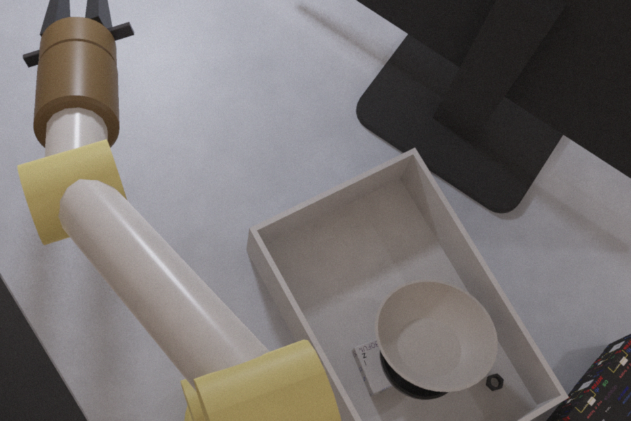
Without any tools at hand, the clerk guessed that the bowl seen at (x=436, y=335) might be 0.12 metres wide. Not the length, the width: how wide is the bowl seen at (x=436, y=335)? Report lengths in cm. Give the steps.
Depth ~ 91.6 cm
Edges: (391, 291), (480, 379)
Apparent size = sqrt((480 - 391)**2 + (379 - 291)**2) = 125 px
Focal length ~ 930 px
Actual size = depth * apparent size / focal length = 91.6 * 125 / 930 = 12.3 cm
